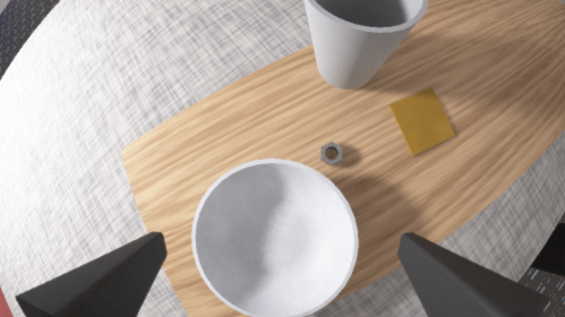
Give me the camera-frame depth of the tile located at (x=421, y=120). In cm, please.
19.9 centimeters
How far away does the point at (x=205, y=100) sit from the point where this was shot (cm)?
22.3 centimeters
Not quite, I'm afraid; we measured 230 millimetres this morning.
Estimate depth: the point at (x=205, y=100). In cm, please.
23 centimeters
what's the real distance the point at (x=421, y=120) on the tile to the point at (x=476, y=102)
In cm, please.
7 centimeters
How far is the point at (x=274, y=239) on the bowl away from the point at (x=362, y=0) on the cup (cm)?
19.9 centimeters
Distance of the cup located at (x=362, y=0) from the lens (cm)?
16.8 centimeters
